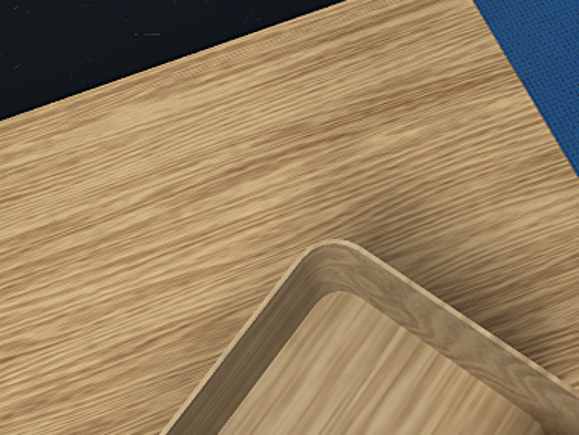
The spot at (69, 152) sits 39.4cm from the camera.
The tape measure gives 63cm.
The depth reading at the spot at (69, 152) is 63cm.
